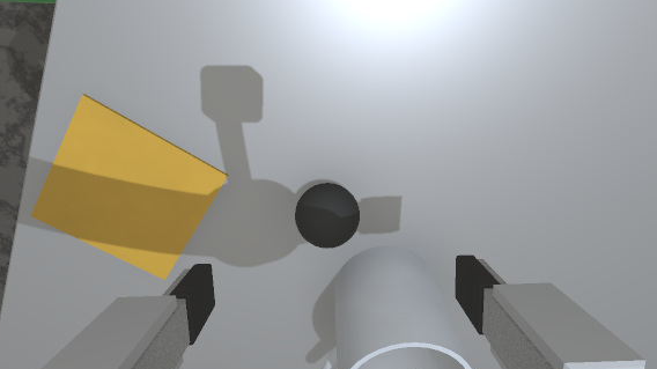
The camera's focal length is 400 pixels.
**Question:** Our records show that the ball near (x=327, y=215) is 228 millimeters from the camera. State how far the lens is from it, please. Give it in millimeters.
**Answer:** 228 mm

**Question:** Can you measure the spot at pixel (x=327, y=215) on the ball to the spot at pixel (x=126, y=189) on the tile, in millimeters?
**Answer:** 135 mm

